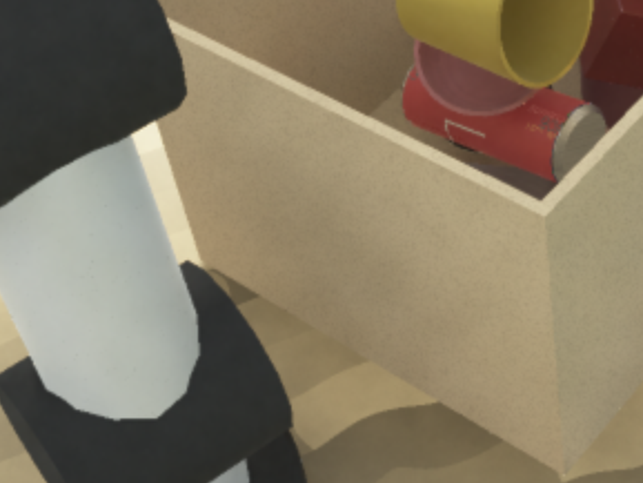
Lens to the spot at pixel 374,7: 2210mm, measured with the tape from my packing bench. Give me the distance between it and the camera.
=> 2210mm, as you mentioned.
